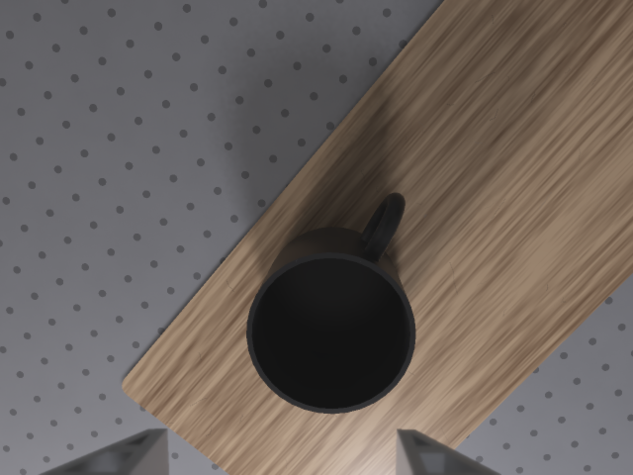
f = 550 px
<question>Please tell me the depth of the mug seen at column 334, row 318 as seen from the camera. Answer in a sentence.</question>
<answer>Its depth is about 37 cm.</answer>
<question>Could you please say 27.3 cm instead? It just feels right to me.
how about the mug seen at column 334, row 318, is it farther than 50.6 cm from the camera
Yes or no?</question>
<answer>No</answer>
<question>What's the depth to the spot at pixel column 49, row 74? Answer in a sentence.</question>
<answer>I'd say 35.5 cm.</answer>
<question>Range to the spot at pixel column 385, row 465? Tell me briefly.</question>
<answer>39.2 cm, roughly.</answer>
